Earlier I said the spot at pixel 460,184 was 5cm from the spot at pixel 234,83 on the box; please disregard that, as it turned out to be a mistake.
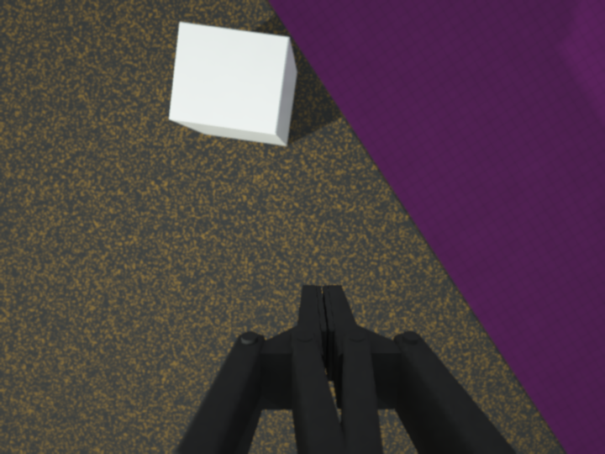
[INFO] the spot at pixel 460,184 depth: 120cm.
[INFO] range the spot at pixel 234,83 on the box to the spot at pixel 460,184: 108cm.
